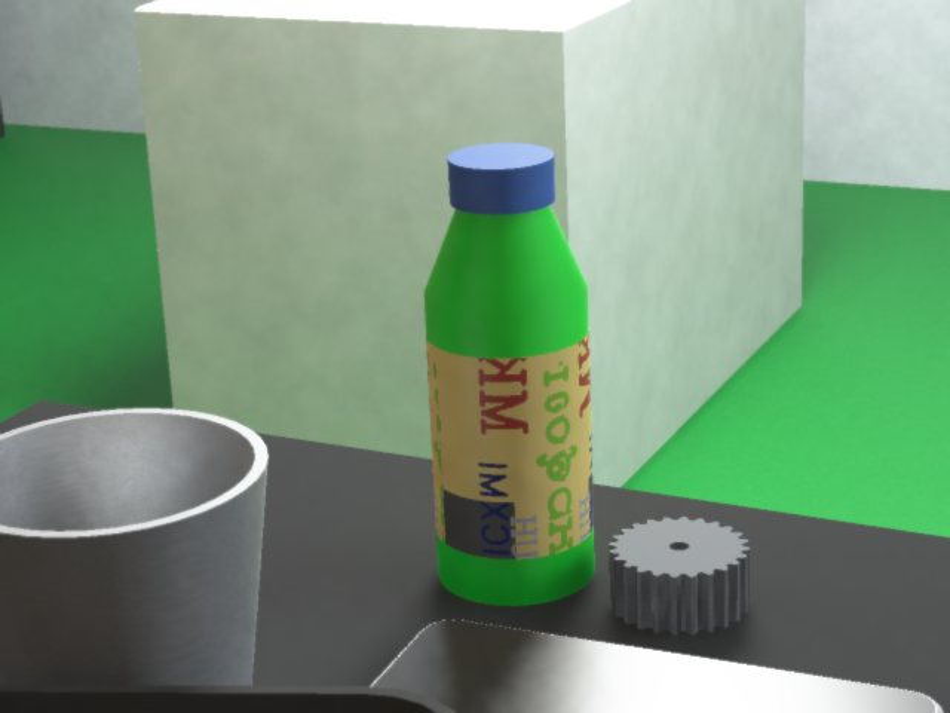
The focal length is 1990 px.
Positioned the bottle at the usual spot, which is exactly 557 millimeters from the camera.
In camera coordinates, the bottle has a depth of 557 millimeters.
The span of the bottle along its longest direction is 134 millimeters.
